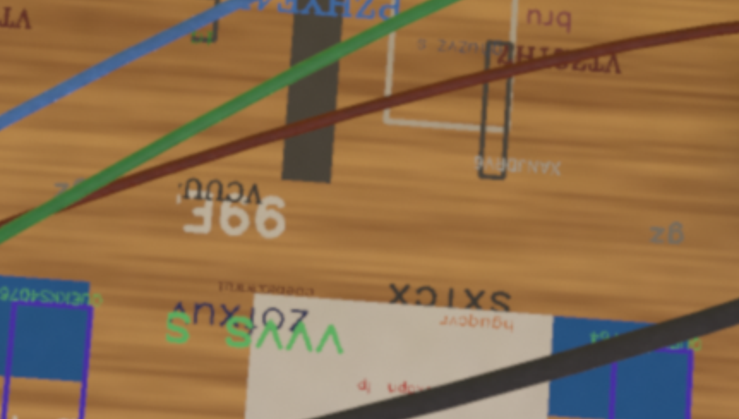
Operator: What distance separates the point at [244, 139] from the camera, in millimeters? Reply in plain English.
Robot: It's about 1261mm away.
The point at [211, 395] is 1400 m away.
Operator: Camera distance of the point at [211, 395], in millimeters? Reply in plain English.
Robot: 1400 m can't be right. It looks like about 1403mm.
